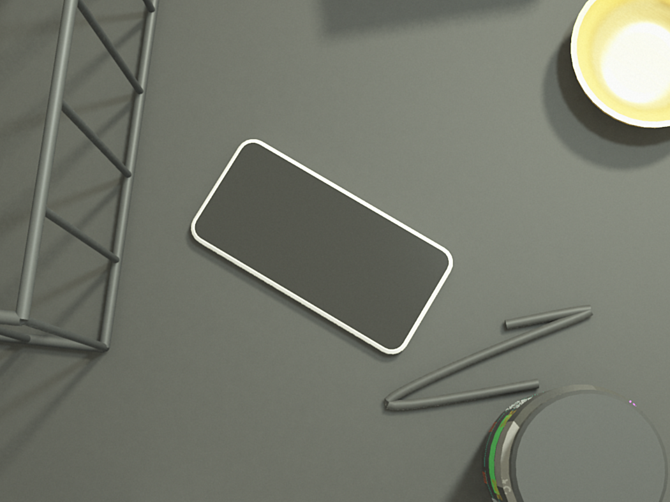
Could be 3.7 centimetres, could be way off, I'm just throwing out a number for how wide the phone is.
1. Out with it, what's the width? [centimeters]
7.1
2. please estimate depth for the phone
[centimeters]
71.3
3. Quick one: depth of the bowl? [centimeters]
73.4
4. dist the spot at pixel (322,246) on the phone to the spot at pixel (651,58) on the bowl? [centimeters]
23.1
